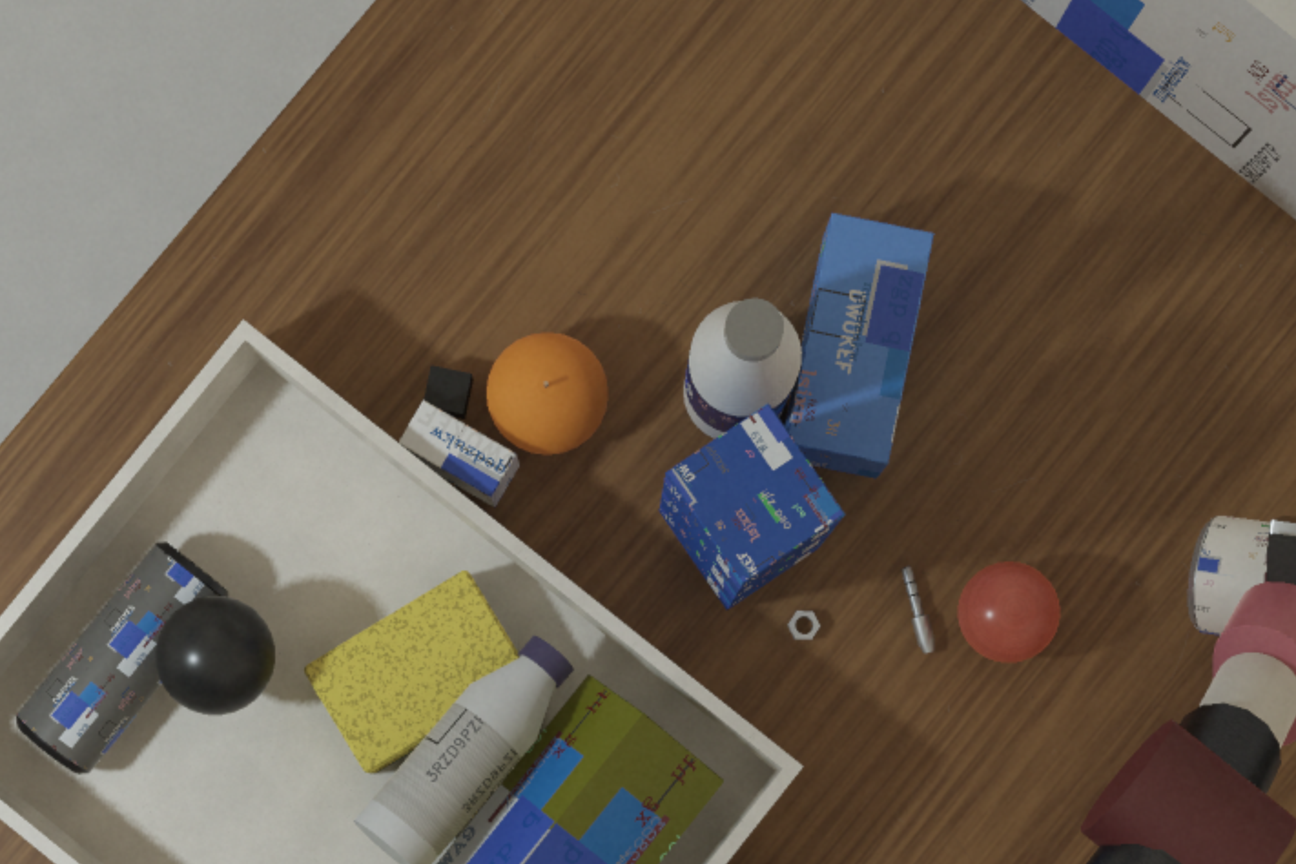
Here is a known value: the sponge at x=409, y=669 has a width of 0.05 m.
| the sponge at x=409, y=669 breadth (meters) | 0.05 |
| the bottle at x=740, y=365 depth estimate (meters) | 1.22 |
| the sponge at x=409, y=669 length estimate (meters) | 0.08 |
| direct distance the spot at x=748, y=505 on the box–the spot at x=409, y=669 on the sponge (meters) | 0.2 |
